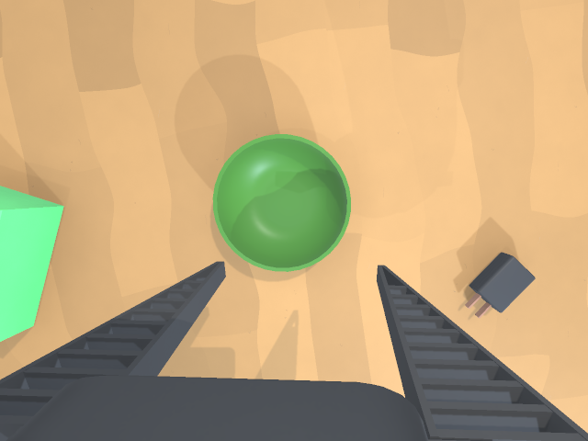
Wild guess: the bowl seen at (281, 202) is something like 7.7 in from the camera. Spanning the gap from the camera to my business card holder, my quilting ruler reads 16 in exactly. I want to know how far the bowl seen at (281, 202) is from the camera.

The depth is 9.8 in.

